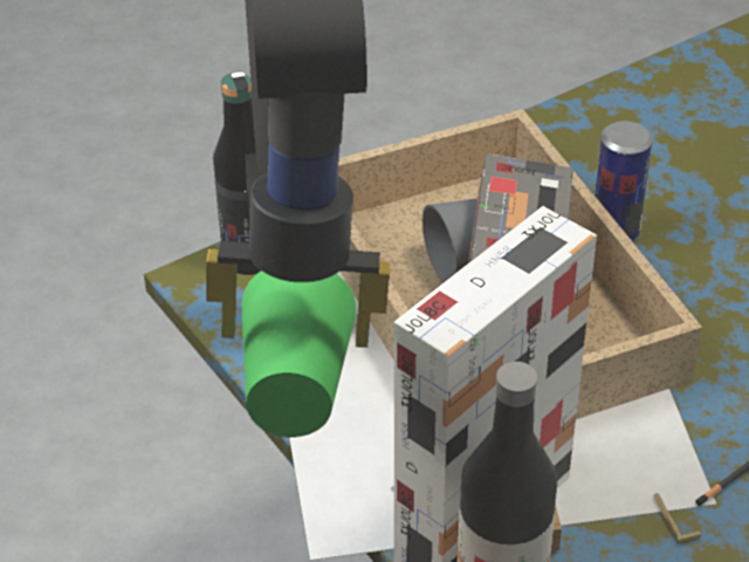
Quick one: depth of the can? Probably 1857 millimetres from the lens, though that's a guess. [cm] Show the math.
Real size ~ 5.3 cm
Edge pixels: (597, 177), (646, 183)
Size in pixels = sqrt((646 - 597)**2 + (183 - 177)**2) = 49 px
Focal length ~ 1620 px
Distance = focal length * real size / size in pixels = 1620 * 5.3 / 49 = 175.2 cm
